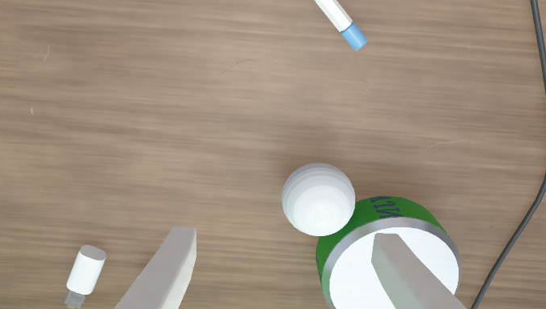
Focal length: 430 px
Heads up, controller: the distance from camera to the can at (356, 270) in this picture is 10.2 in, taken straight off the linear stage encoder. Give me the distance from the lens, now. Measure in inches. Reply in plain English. The camera is separated from the can at (356, 270) by 10.2 in.
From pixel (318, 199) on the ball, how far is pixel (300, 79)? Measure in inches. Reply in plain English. The 3D distance between pixel (318, 199) on the ball and pixel (300, 79) comes to 2.8 in.
